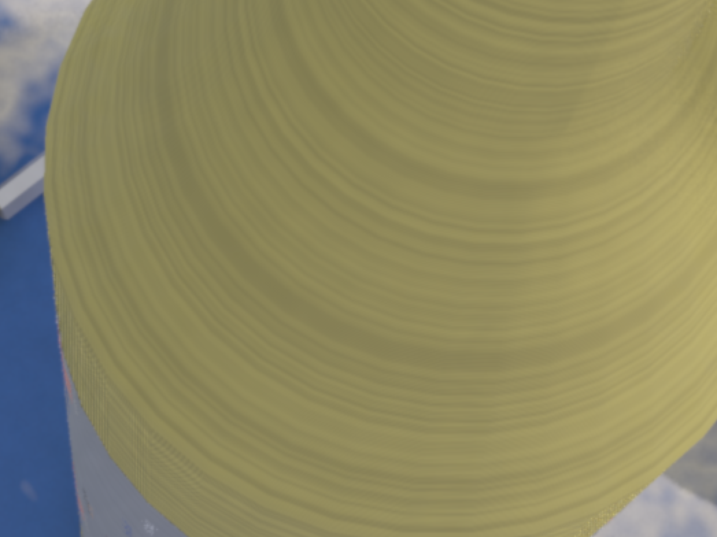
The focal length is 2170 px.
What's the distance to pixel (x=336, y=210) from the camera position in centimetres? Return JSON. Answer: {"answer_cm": 17.5}
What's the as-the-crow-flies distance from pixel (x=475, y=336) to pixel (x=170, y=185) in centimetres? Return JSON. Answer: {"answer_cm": 3}
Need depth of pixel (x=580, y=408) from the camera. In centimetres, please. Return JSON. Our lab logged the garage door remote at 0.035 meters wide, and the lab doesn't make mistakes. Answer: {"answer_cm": 19.4}
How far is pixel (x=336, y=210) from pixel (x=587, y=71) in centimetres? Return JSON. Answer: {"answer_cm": 2.9}
